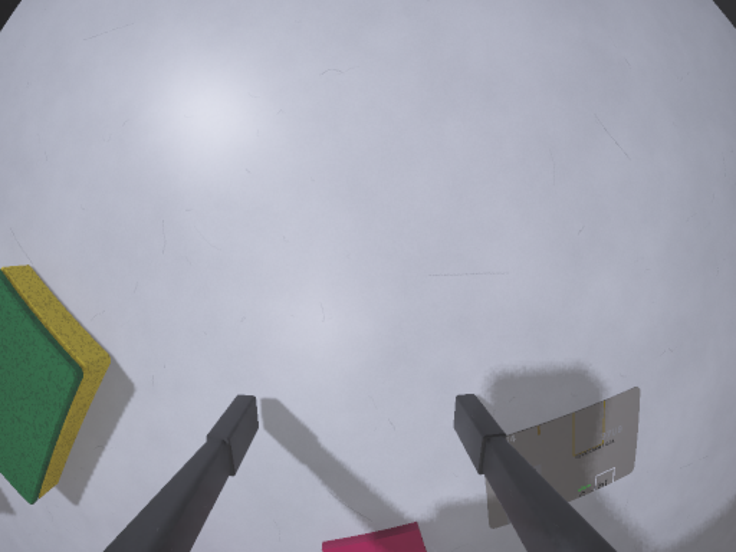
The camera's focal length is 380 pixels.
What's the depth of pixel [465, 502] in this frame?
Depth: 5.8 in.
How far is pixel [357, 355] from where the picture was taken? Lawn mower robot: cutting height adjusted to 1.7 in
5.6 in or so.
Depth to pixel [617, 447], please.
About 5.9 in from the camera.
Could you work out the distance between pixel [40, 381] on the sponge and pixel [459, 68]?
Somewhere around 8.4 in.
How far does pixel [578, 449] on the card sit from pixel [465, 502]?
Roughly 2.3 in in a straight line.
